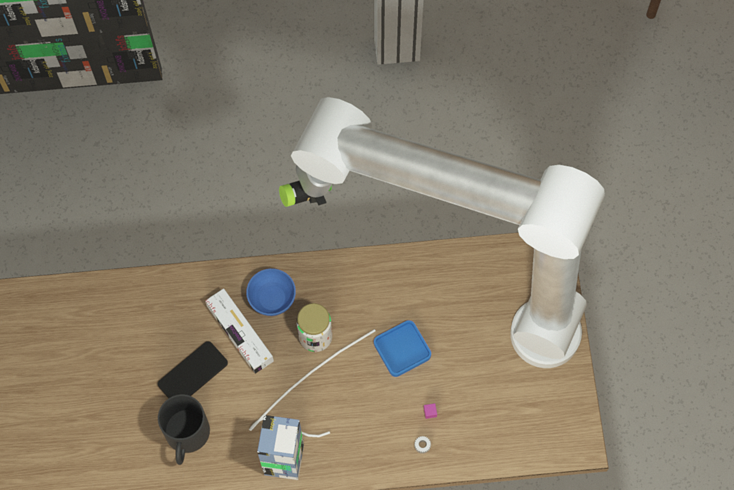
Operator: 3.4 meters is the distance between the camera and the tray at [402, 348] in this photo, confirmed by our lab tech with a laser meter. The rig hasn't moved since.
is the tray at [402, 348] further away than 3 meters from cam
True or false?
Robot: true
